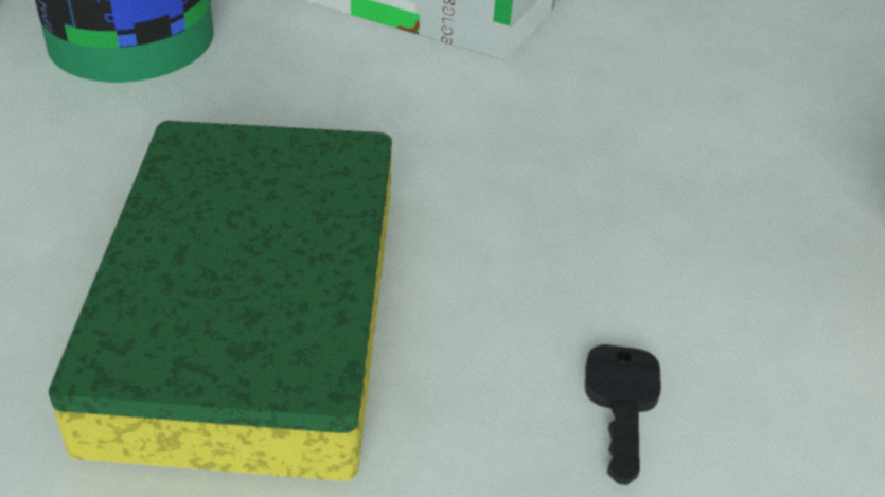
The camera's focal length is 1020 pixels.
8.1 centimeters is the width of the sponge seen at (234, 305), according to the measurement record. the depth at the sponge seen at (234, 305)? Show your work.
Physical size = 8.1 cm (your figure)
Edge pixels: (91, 284), (376, 308)
Size in the image = sqrt((376 - 91)**2 + (308 - 284)**2) = 286 px
Depth = focal length * physical size / size in the image = 1020 * 8.1 / 286 = 28.9 cm
